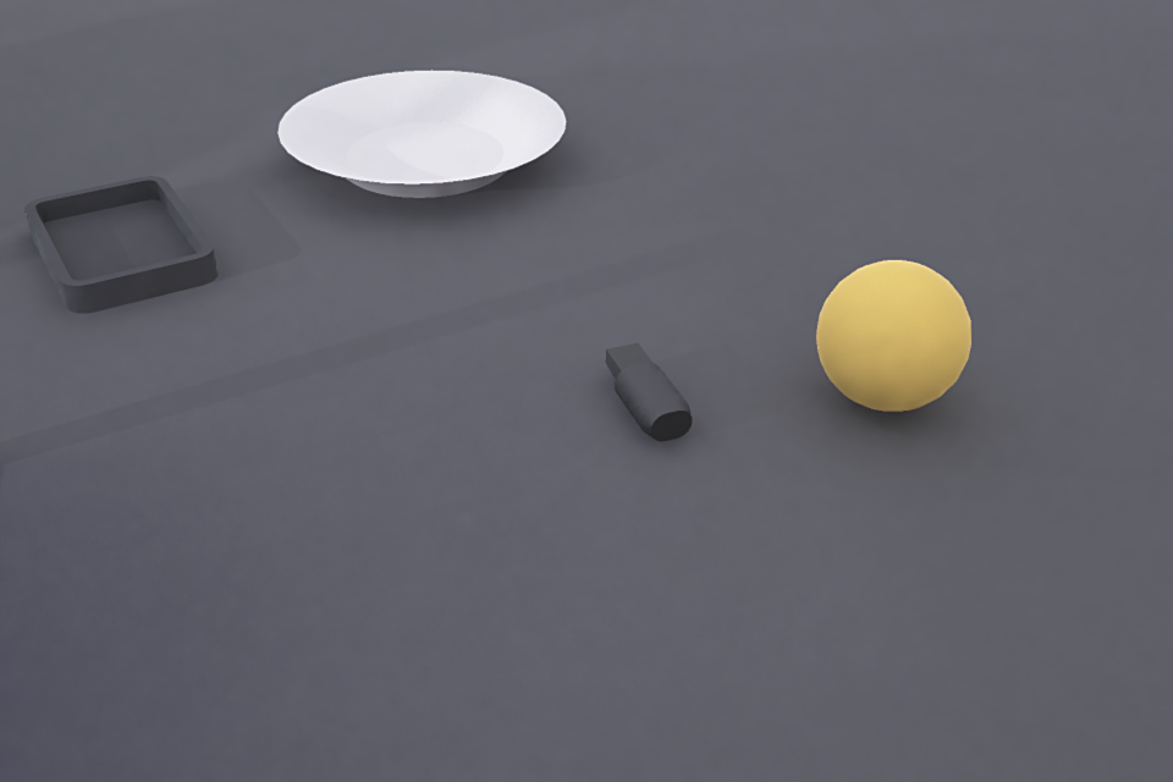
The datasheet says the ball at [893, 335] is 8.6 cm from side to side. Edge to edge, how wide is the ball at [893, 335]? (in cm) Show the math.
Physical size ~ 8.6 cm (from the question)
Answer: 8.6 cm
